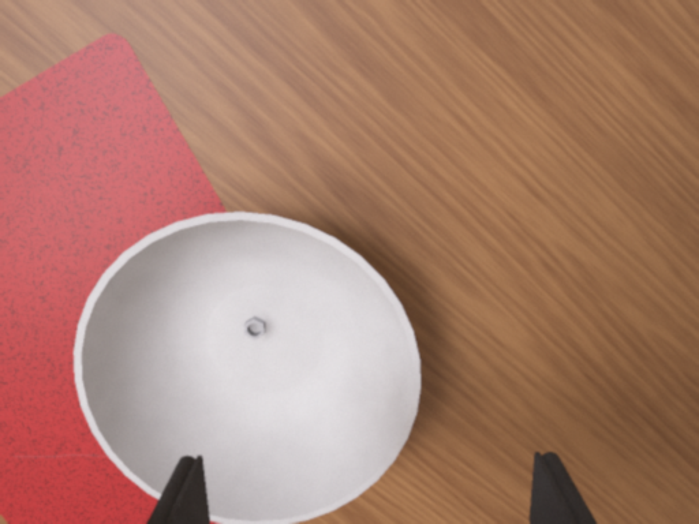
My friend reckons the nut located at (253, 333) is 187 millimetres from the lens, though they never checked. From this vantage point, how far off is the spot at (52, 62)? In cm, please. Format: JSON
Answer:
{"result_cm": 23.7}
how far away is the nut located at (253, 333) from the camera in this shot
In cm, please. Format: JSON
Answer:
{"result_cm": 26.3}
